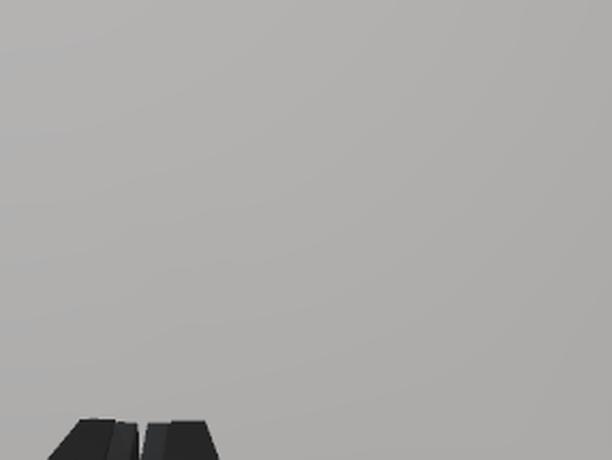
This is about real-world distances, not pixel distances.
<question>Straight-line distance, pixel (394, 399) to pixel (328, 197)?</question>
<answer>about 33 mm</answer>
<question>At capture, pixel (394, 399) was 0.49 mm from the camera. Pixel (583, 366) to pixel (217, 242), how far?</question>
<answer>about 56 mm</answer>
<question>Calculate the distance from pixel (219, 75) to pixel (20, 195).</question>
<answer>about 31 mm</answer>
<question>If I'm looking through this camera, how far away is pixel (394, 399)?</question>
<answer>It looks closer to 130 mm, so I'd double-check that 0.49 mm.</answer>
